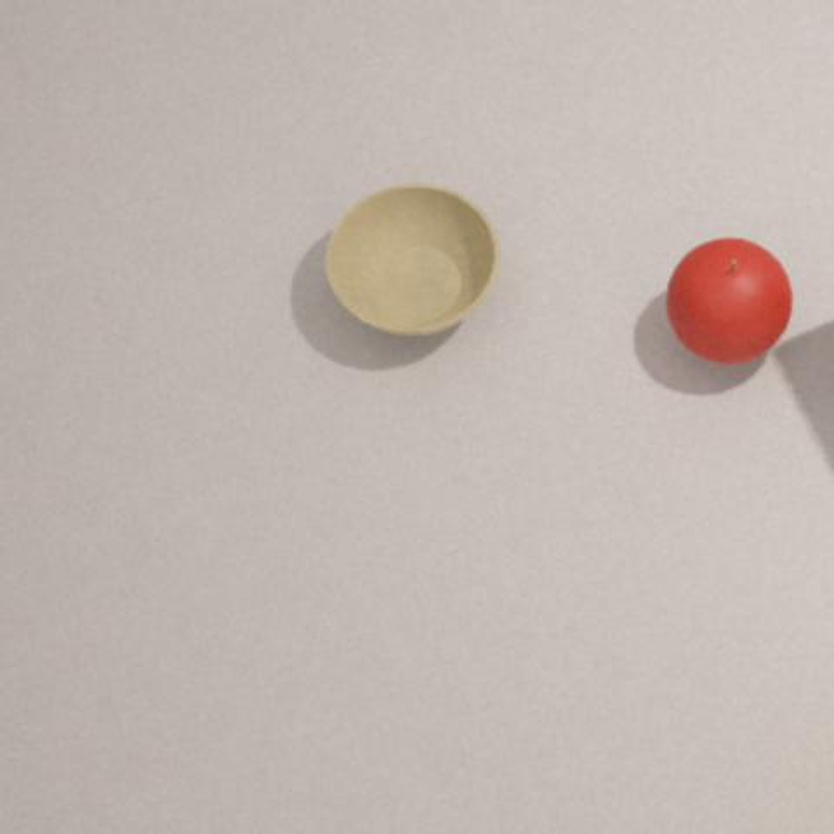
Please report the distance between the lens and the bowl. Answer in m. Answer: 1.28 m
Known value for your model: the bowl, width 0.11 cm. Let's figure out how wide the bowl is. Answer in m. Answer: That 0.11 cm doesn't fit this picture. I'd estimate 0.11 m.
